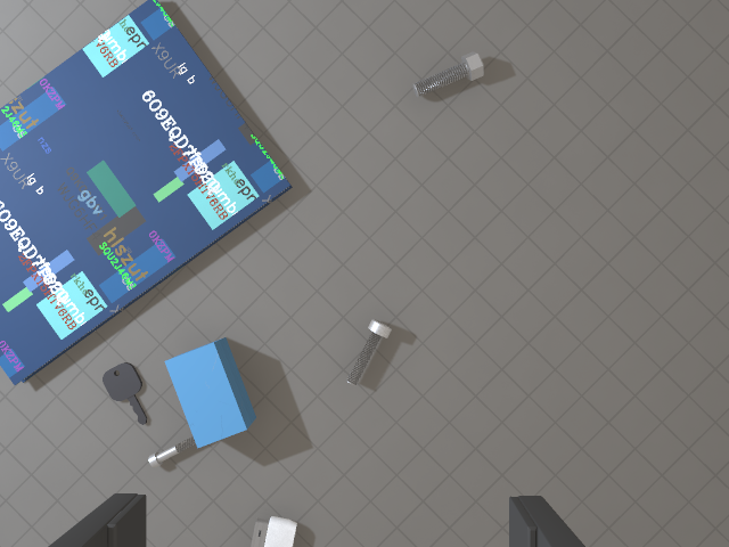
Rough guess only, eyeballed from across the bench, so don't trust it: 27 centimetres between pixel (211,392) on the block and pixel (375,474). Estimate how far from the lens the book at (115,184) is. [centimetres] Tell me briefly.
The book at (115,184) sits about 39 centimetres away.

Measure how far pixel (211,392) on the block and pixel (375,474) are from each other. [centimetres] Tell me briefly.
13 centimetres or so.

